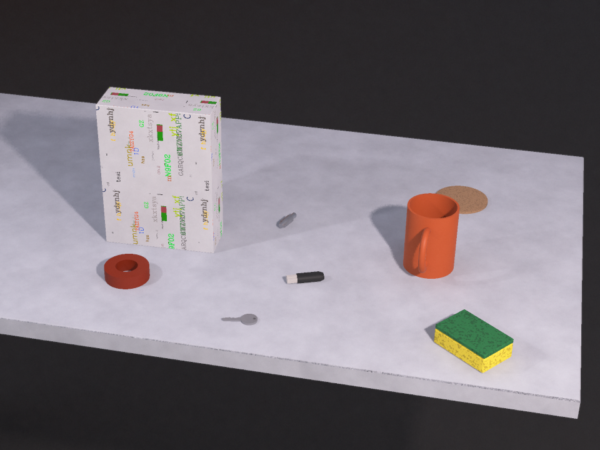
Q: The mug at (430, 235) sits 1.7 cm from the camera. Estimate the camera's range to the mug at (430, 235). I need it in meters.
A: About 1.66 metres, going by the photo. Is 1.7 cm a typo?
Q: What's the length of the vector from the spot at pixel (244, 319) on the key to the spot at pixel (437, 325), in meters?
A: Roughly 0.26 metres
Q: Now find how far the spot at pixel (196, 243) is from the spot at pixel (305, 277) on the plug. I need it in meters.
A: Roughly 0.18 metres
